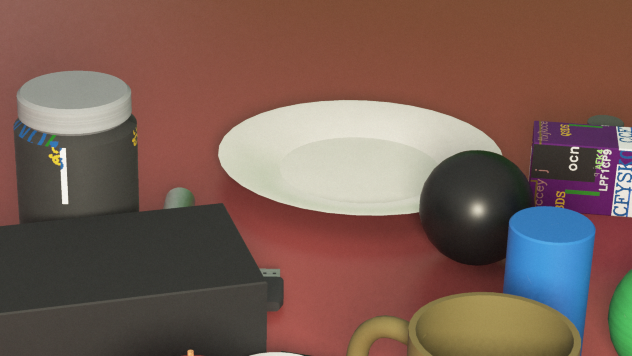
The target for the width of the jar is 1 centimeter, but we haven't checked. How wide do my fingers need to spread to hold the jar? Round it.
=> I'd estimate 6 centimeters.
